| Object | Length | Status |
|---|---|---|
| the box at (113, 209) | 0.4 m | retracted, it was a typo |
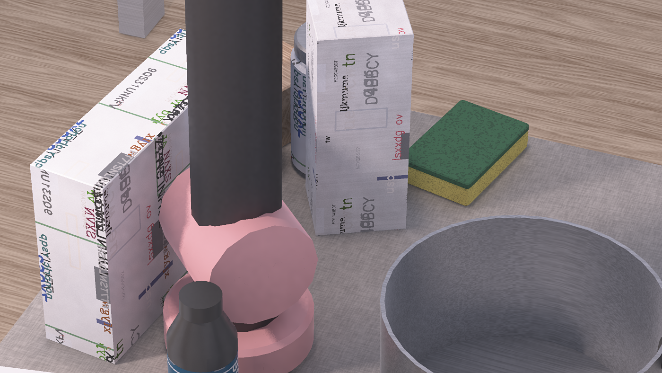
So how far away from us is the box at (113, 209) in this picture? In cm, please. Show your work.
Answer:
True size ≈ 19.8 cm
Edges: (107, 94), (115, 362)
Apparent size = sqrt((115 - 107)^2 + (362 - 94)^2) = 268 px
Focal length ≈ 2070 px
Distance = focal length * true size / apparent size = 2070 * 19.8 / 268 = 152.9 cm
